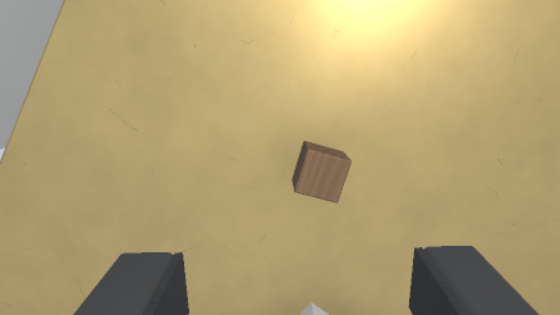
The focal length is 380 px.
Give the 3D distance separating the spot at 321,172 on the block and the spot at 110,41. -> 15.2 centimeters
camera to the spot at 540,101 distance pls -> 25.2 centimeters
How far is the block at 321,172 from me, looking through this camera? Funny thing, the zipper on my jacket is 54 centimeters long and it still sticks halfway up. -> 23 centimeters
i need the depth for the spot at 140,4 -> 23.1 centimeters
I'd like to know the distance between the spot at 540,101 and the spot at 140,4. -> 26.9 centimeters
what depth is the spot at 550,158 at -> 26.2 centimeters
